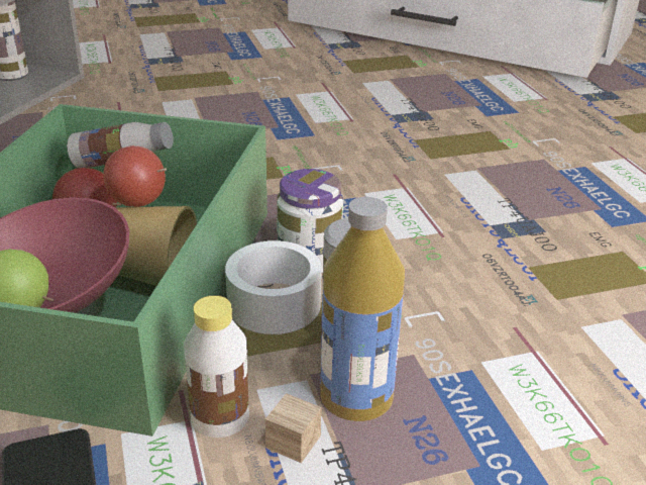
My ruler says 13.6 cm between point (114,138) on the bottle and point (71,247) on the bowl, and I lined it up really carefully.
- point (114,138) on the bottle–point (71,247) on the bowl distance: 13.6 cm.
